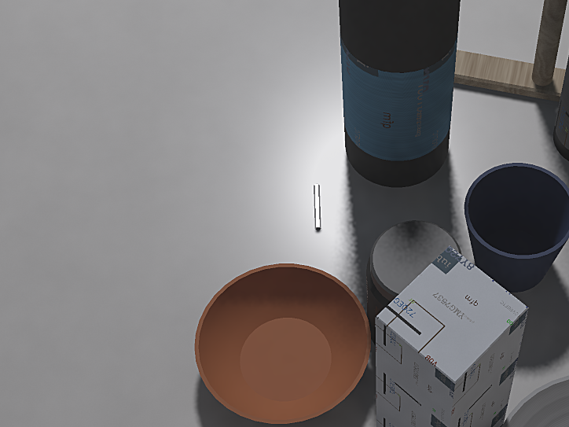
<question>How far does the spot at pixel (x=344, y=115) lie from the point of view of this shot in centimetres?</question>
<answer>101.3</answer>
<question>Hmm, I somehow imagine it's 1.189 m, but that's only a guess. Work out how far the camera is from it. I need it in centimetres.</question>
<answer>101.3</answer>
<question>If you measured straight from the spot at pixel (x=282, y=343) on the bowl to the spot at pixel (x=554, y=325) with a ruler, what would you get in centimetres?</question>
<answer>21.1</answer>
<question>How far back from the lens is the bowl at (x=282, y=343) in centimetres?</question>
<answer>96.9</answer>
